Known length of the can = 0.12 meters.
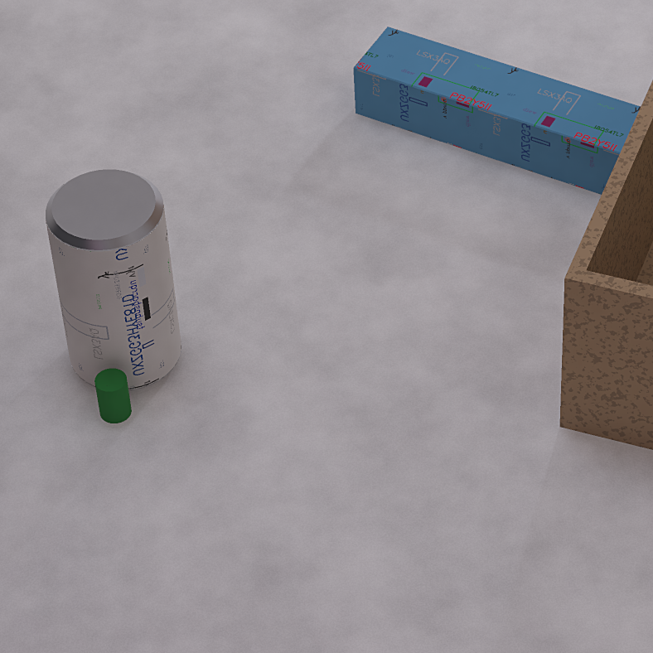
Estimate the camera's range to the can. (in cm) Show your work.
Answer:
Actual span ≈ 12.0 cm (given)
Endpoints: (99, 170), (125, 373)
Apparent span = √((125 - 99)² + (373 - 170)²) = 205 px
Focal length ≈ 2470 px
Distance = focal length · actual span / apparent span = 2470 · 12.0 / 205 = 144.6 cm
